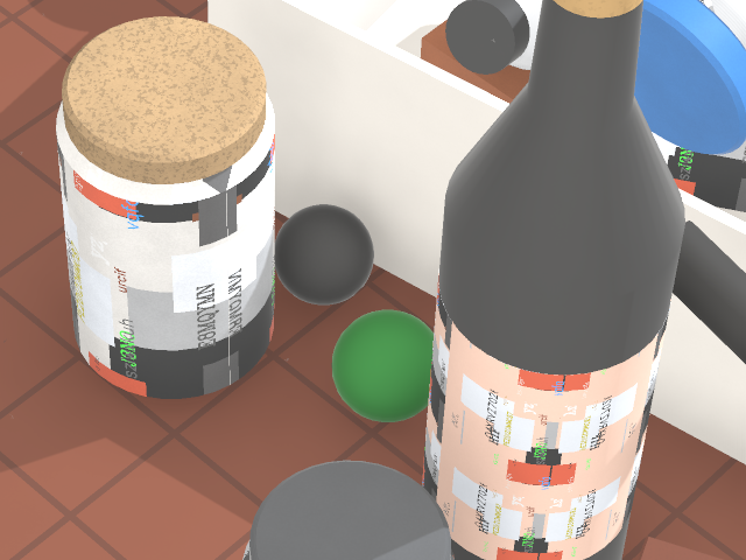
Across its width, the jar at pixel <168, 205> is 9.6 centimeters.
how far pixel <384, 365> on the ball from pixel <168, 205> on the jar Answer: Approximately 13.9 centimeters
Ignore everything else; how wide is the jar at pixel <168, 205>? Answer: 9.6 centimeters
